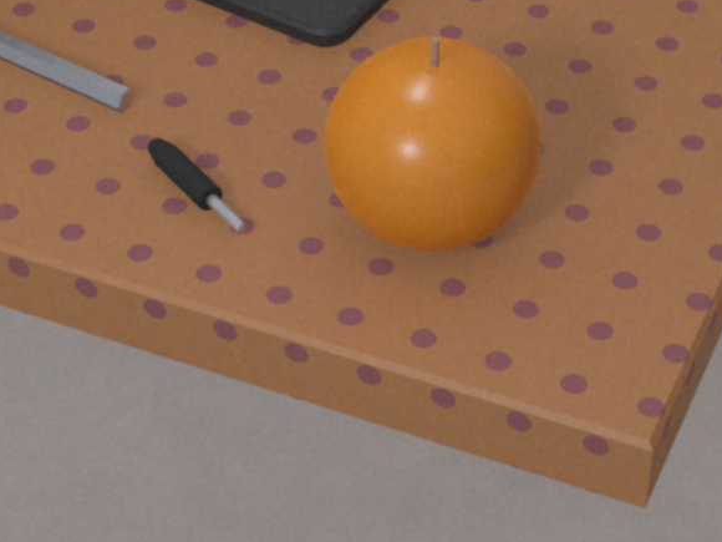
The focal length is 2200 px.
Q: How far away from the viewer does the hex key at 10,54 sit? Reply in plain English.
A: The camera is 77.8 cm from the hex key at 10,54.
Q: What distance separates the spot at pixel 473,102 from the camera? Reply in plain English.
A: It's about 67.4 cm away.
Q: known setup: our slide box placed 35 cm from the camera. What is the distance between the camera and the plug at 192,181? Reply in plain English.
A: The plug at 192,181 sits about 72.5 cm away.
